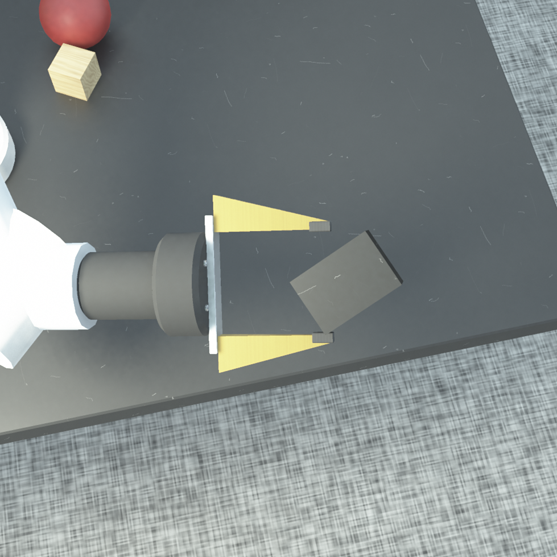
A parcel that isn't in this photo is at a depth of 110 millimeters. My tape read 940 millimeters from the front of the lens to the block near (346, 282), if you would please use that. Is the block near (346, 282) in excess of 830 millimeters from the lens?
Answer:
Yes.
